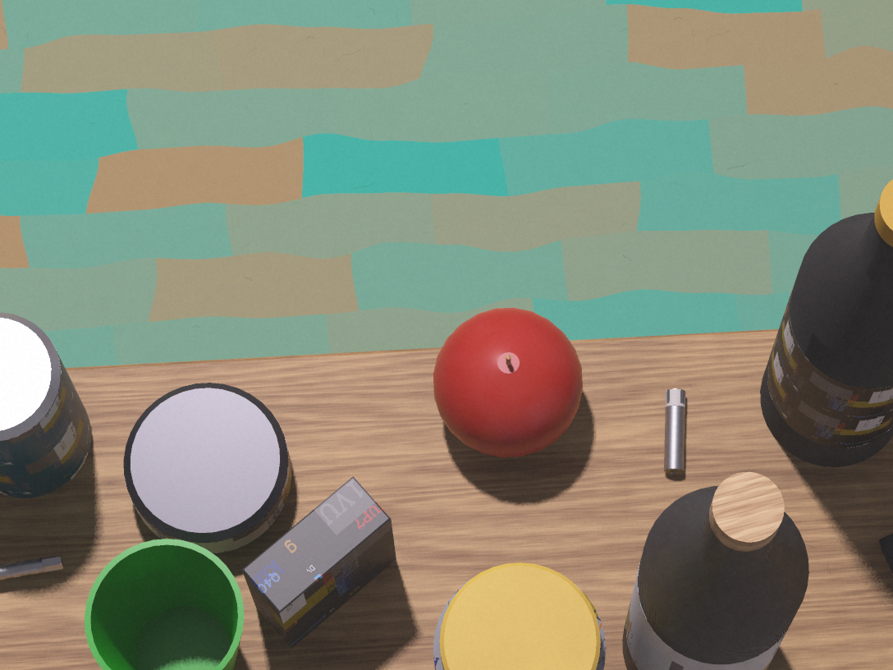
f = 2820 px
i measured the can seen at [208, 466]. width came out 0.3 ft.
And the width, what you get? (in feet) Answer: 0.3
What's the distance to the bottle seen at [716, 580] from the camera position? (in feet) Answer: 4.2
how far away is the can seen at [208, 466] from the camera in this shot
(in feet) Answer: 5
